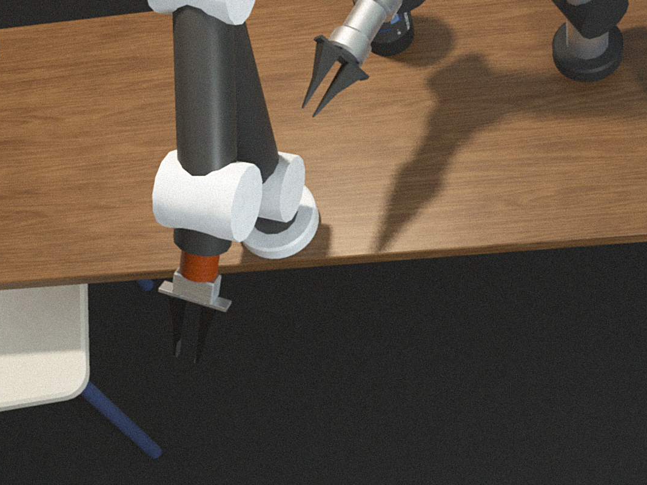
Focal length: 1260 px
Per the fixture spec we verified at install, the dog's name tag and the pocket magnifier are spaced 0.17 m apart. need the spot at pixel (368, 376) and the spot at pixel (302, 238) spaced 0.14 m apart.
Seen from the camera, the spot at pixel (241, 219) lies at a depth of 1.62 m.
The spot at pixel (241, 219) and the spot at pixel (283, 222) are 0.35 m apart.
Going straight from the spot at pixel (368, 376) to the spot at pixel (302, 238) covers 0.66 m.
